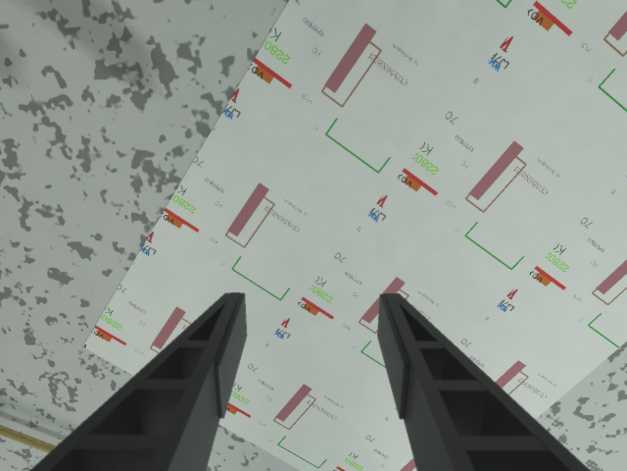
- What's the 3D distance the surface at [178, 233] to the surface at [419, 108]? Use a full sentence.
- The surface at [178, 233] and the surface at [419, 108] are 11.7 cm apart.
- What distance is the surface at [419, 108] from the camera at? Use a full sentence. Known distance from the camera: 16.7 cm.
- The distance between the lens and the surface at [419, 108] is 16.7 cm.
